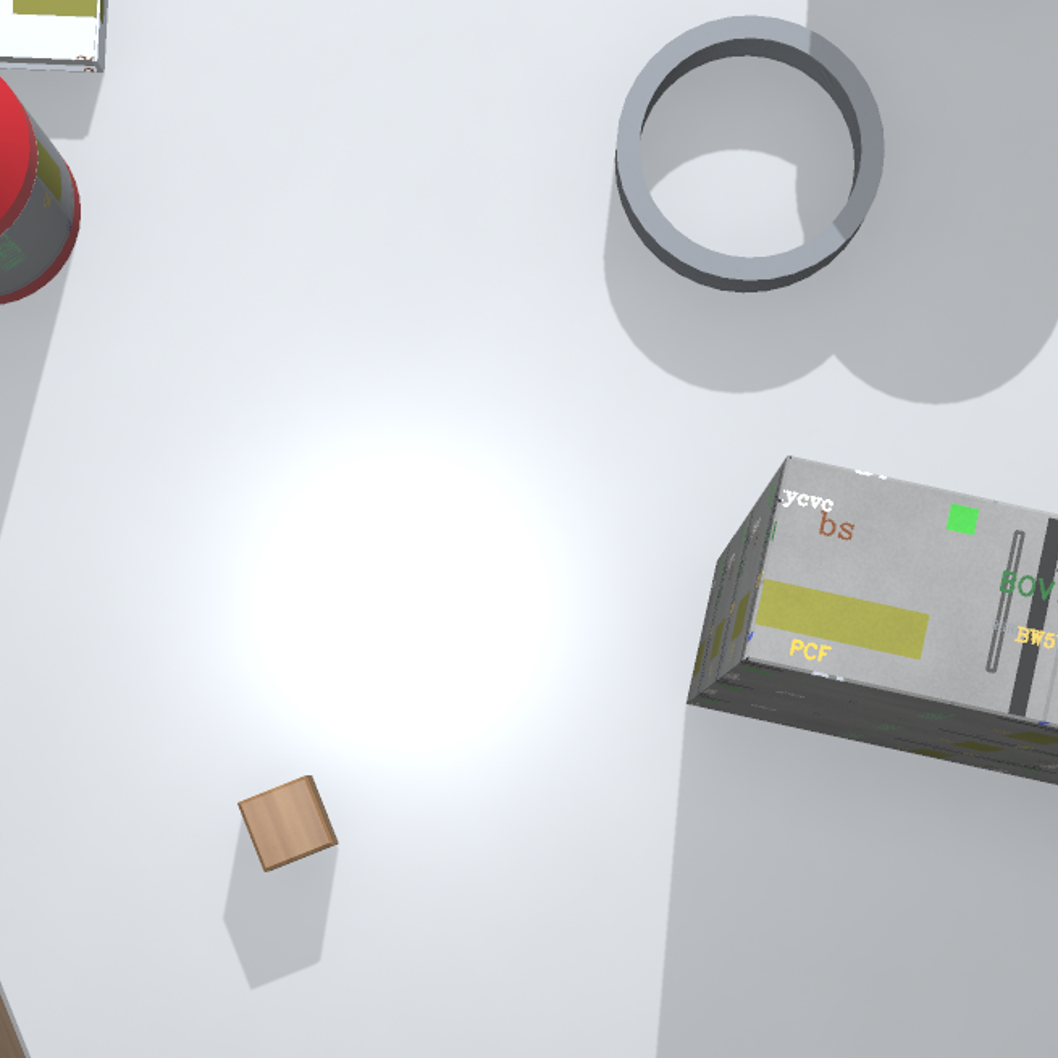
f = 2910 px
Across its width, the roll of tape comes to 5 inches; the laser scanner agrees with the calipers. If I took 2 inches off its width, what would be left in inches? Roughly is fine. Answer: 3 inches
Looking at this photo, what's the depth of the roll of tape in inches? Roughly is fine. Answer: around 55 inches
